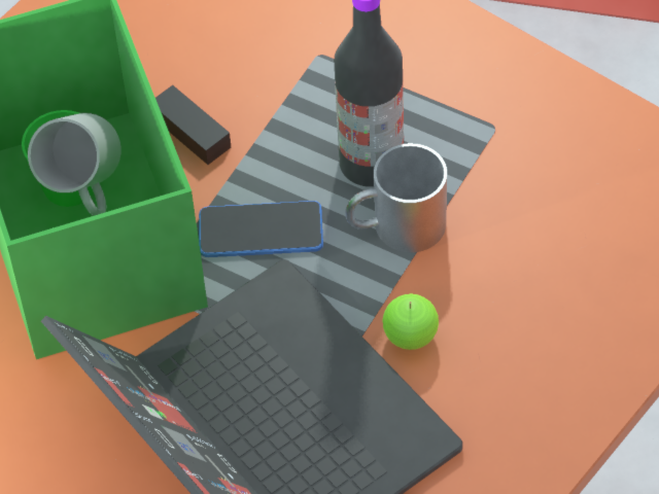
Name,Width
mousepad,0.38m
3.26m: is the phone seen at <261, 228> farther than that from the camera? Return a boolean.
False
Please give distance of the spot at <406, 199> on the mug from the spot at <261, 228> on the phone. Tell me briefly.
The distance is about 0.17m.
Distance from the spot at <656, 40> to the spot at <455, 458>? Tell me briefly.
Somewhere around 1.53m.
